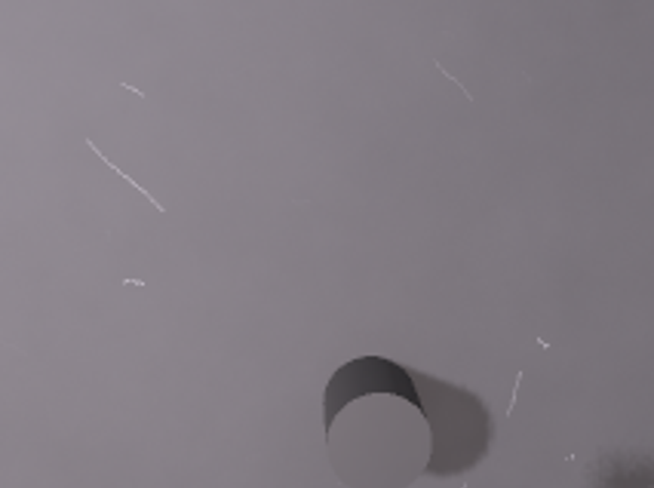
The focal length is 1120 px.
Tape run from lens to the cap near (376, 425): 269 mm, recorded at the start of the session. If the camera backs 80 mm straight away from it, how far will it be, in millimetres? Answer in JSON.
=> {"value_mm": 349}
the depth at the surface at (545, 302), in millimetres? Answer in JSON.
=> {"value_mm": 303}
